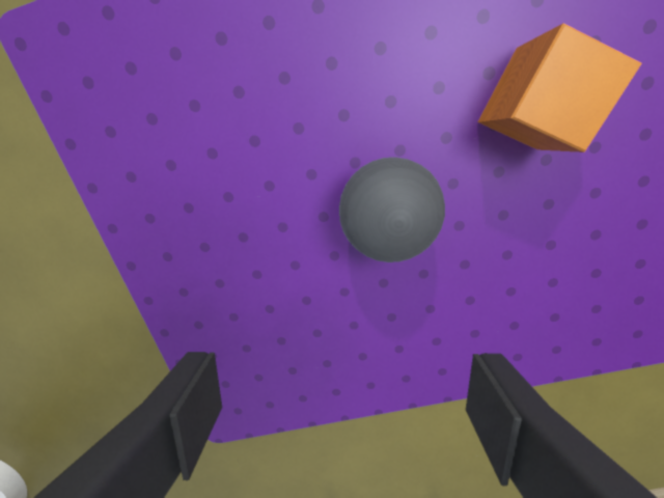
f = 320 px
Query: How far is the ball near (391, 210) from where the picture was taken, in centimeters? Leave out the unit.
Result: 17.5
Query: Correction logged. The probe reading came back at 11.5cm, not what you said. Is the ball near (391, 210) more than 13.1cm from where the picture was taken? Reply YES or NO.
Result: NO
